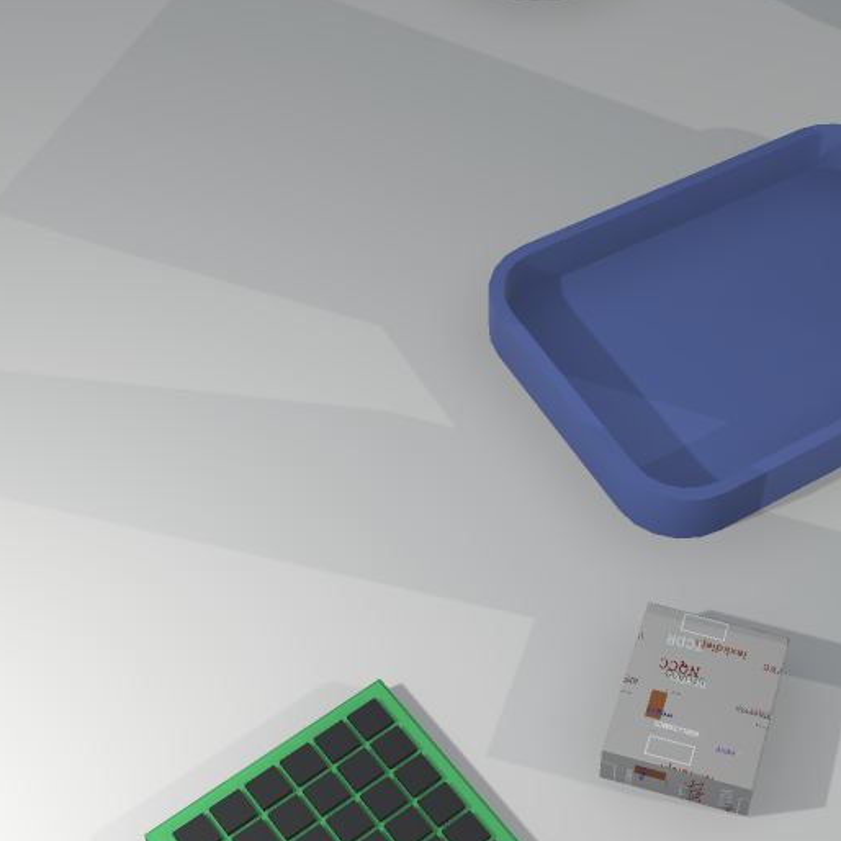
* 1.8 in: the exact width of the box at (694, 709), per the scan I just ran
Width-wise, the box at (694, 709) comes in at 1.8 in.
